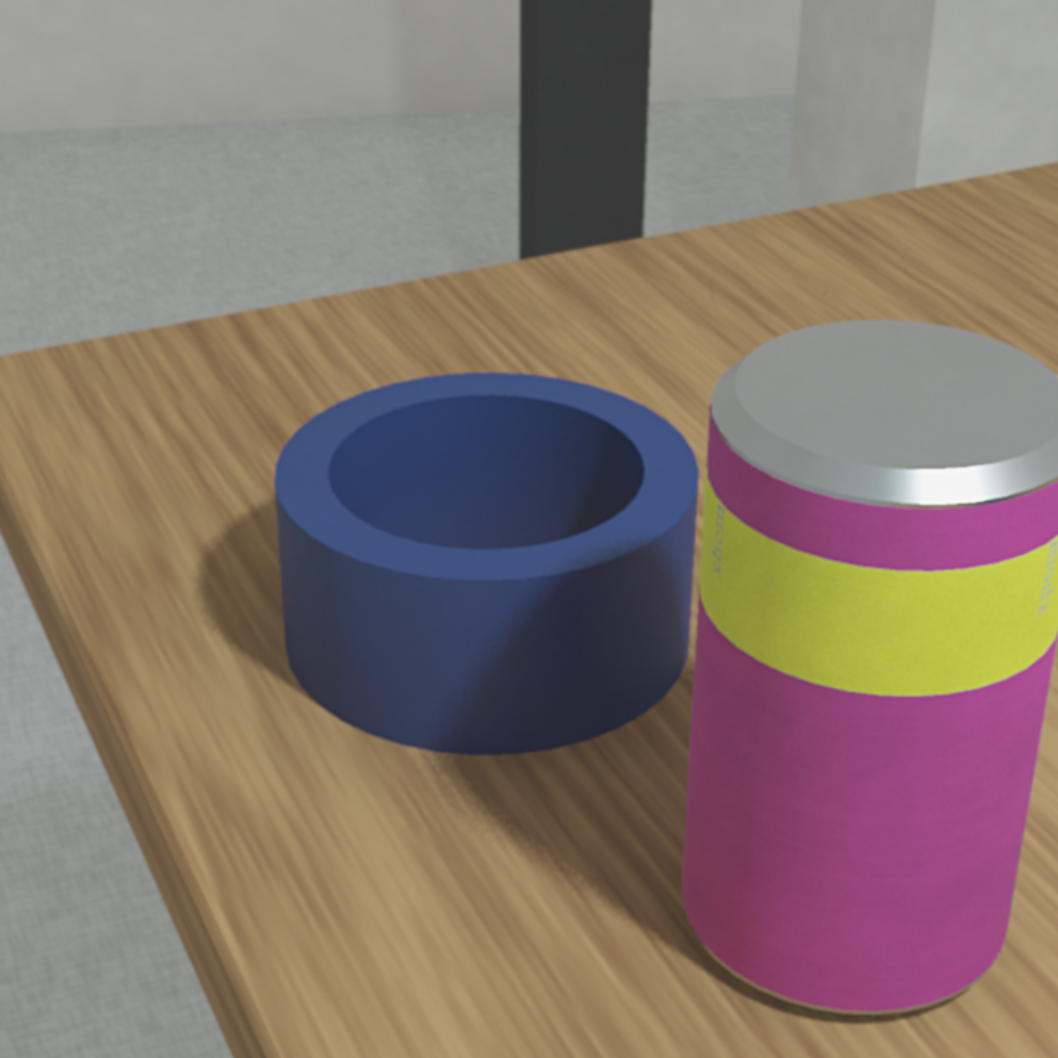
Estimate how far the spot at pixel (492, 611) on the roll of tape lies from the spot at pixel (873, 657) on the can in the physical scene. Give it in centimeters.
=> 12 cm
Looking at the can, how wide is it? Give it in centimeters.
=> 6 cm
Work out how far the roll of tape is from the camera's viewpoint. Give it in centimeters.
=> 46 cm
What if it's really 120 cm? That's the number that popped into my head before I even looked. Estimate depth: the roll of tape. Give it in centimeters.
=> 46 cm
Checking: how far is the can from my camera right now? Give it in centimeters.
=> 35 cm
